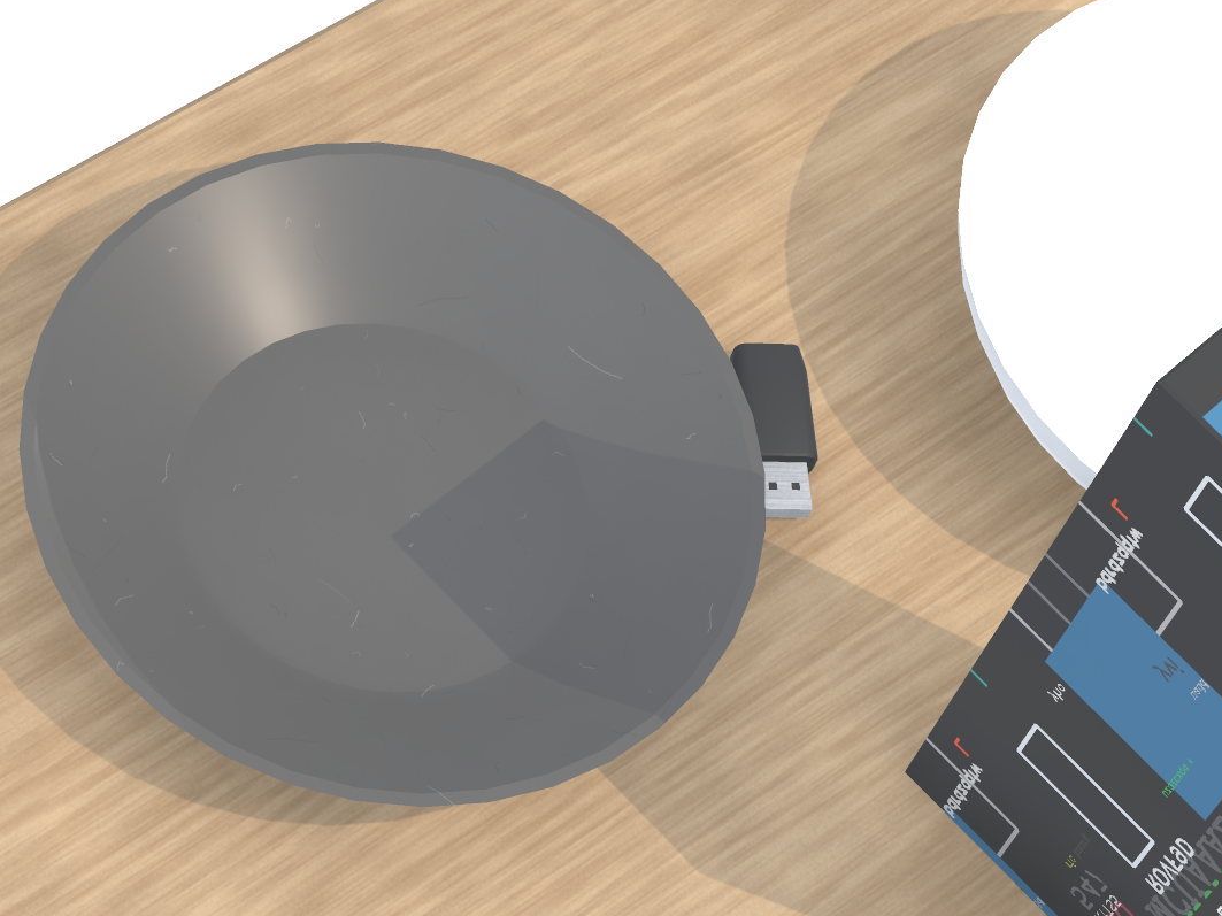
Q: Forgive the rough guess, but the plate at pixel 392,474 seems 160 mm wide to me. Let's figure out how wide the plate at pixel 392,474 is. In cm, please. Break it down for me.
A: Distance from the camera: about 94.1 cm
Endpoints: (29, 374), (756, 574)
Apparent size = sqrt((756 - 29)^2 + (574 - 374)^2) = 754 px
Focal length: about 4400 px
True size = distance from the camera * apparent size / focal length = 94.1 * 754 / 4400 = 16.1 cm
